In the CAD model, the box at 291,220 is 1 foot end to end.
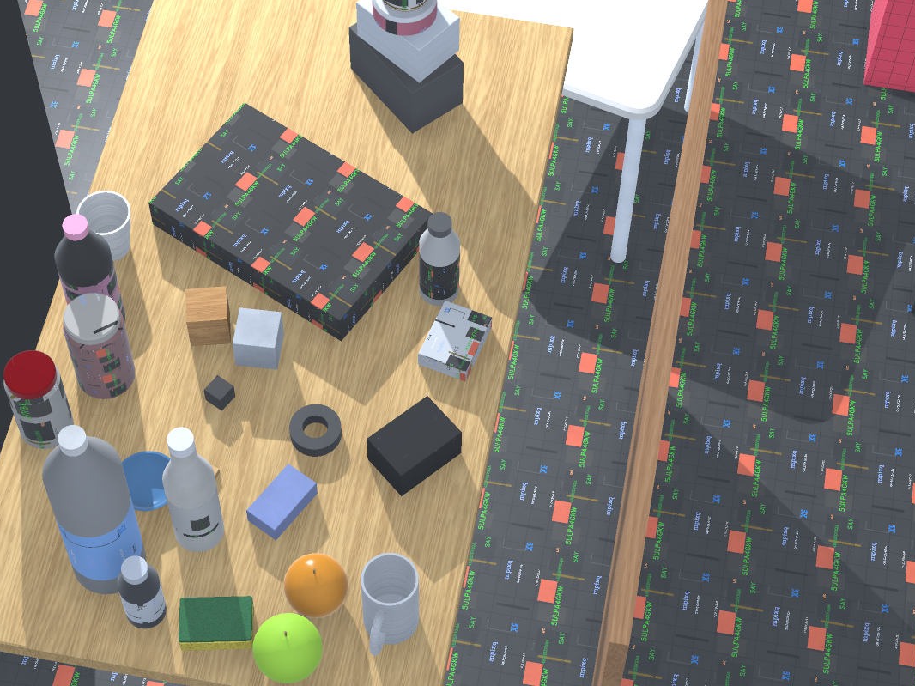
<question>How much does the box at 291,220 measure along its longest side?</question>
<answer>1 foot</answer>
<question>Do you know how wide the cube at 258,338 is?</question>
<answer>approx. 0.2 feet</answer>
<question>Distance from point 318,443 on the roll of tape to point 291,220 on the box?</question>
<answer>approx. 1 foot</answer>
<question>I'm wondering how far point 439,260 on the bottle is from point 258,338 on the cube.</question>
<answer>approx. 0.8 feet</answer>
